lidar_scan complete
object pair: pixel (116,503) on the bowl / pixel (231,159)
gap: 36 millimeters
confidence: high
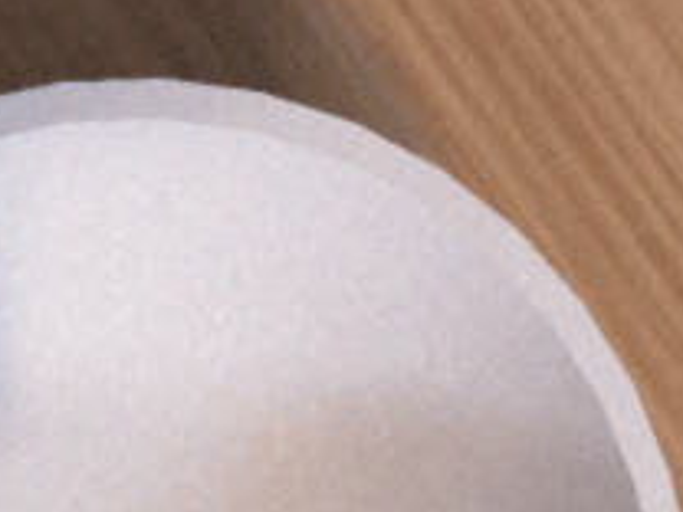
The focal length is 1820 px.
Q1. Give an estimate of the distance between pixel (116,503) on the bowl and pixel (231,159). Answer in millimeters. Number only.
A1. 36

